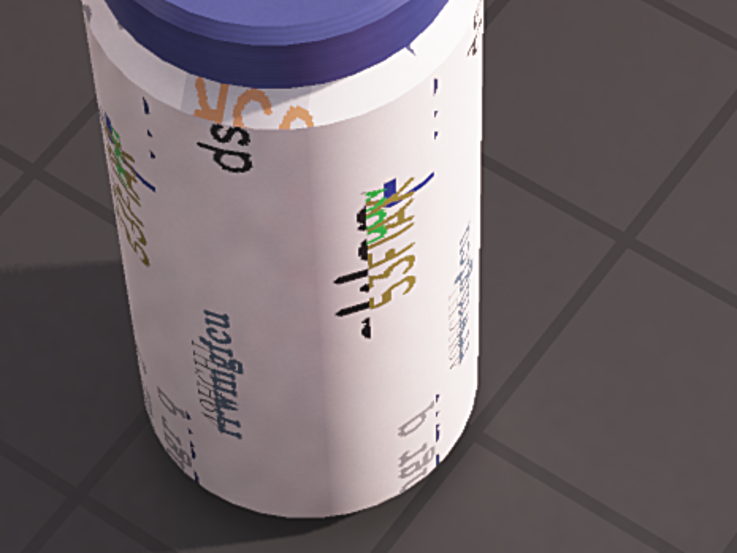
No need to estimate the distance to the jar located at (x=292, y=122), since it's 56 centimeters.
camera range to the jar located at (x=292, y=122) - 56 centimeters
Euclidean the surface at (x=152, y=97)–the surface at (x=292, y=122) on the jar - 2.6 centimeters
